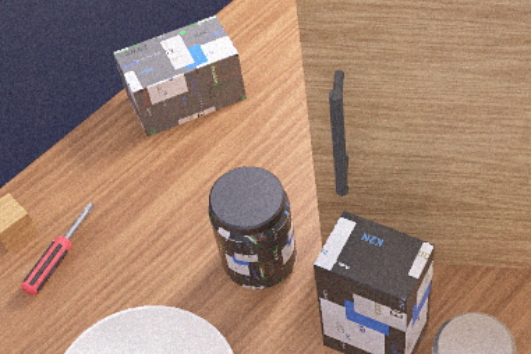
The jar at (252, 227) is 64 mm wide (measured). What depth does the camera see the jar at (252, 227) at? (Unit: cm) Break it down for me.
Actual size ~ 6.4 cm (as stated)
Edge pixels: (215, 234), (291, 221)
Size in the image = sqrt((291 - 215)**2 + (234 - 221)**2) = 77 px
Focal length ~ 1010 px
Depth = focal length * actual size / size in the image = 1010 * 6.4 / 77 = 83.9 cm
